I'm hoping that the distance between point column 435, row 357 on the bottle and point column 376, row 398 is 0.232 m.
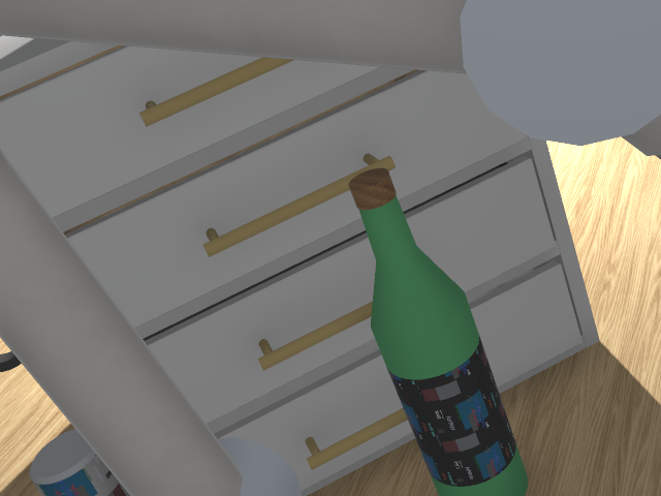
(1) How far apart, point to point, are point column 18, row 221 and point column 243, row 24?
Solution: 0.226 m
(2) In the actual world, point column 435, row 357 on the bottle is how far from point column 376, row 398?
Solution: 0.162 m
